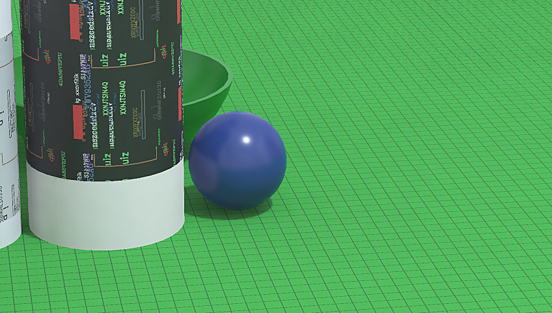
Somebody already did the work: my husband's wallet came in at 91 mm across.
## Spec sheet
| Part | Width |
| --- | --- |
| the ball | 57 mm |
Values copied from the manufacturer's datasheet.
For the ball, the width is 57 mm.
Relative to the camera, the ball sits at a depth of 1065 mm.
